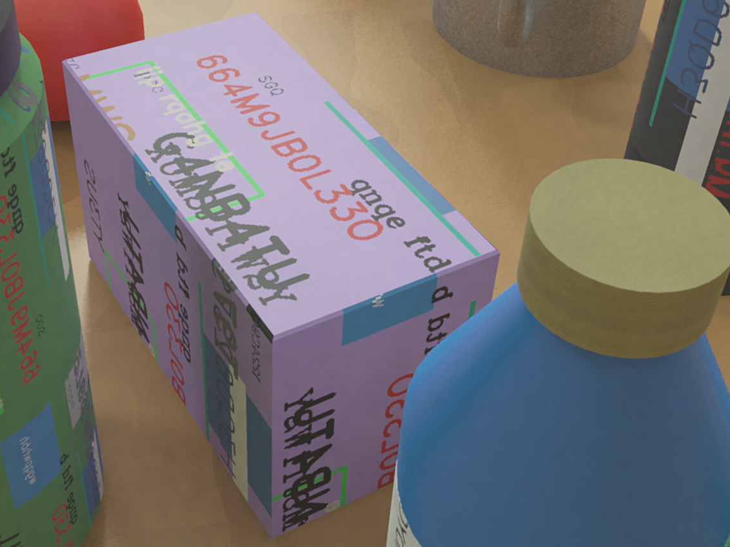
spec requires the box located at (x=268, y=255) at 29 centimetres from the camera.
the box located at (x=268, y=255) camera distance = 27 centimetres
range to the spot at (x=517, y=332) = 18 centimetres
